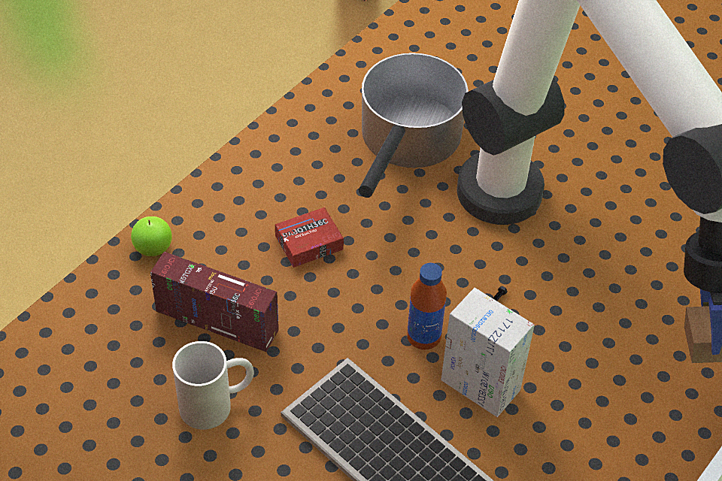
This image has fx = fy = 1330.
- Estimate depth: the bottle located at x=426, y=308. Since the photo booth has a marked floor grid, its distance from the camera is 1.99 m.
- 1.99 m
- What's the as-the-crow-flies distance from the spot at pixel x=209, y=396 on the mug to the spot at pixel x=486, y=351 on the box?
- 0.4 m
